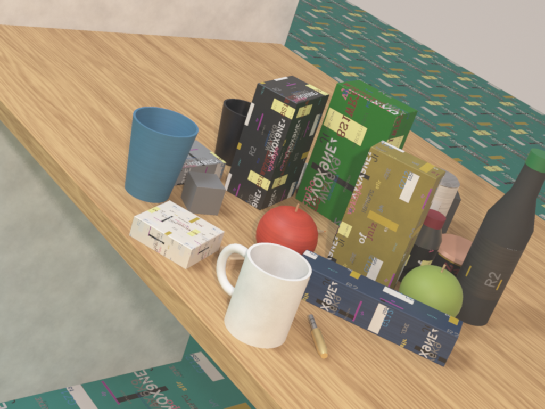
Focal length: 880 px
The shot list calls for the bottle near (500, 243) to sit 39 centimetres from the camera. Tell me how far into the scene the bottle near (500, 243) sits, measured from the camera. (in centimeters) 105.5 centimetres
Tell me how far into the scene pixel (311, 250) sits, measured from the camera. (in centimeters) 106.8 centimetres
